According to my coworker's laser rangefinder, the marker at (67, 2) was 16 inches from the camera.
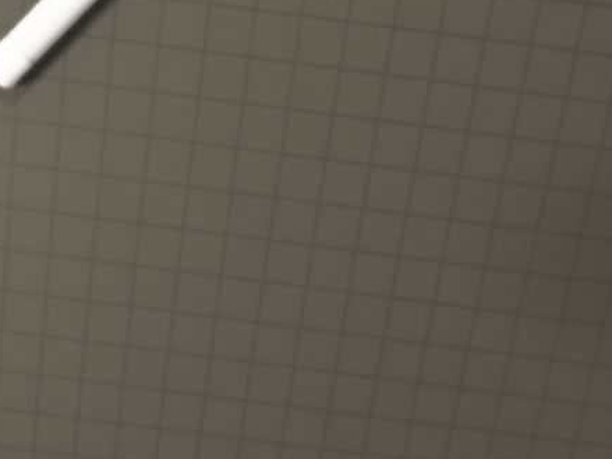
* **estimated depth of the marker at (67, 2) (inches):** 16
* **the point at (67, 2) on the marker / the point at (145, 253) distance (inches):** 5.1
